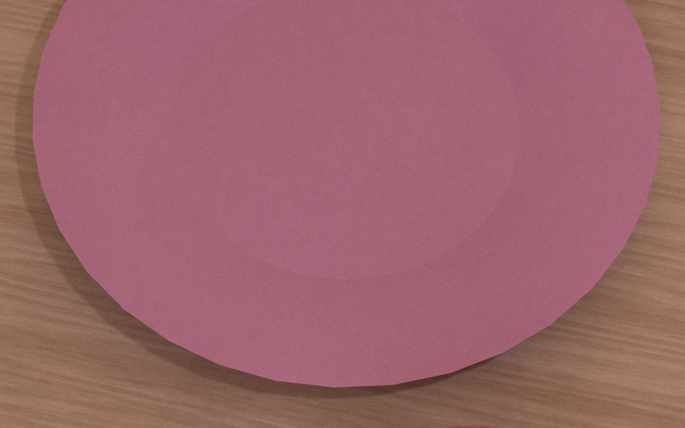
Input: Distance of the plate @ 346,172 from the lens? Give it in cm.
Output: 60.3 centimetres
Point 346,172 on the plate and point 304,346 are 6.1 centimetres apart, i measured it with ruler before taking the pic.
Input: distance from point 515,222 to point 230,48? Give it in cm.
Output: 10 centimetres
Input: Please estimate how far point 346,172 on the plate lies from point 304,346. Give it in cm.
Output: 6.1 centimetres
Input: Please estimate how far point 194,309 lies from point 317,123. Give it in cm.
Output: 7.3 centimetres
